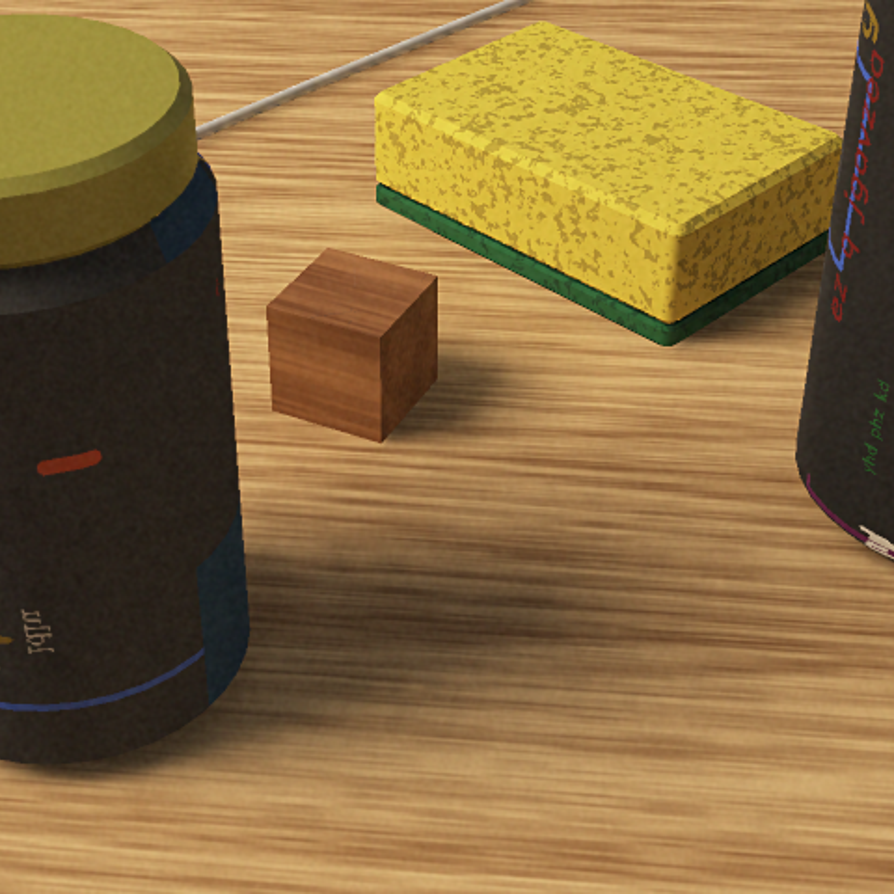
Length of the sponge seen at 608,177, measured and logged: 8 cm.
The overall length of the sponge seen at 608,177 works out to 8 cm.
